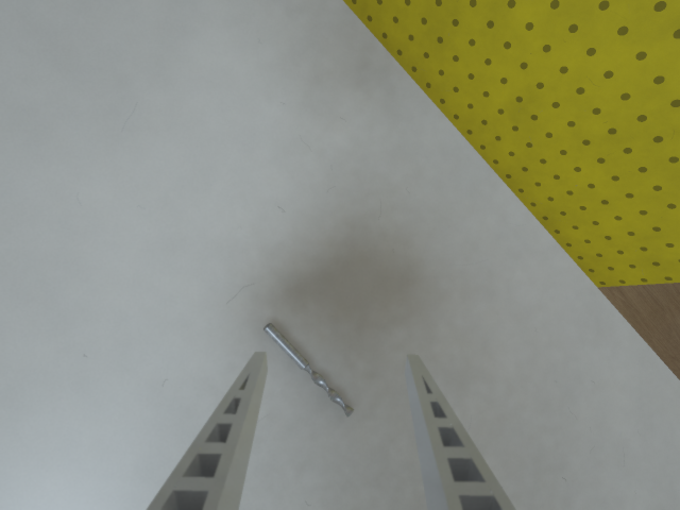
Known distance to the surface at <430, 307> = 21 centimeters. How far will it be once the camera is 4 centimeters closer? 17 centimeters
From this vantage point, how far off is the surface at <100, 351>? 15.1 centimeters
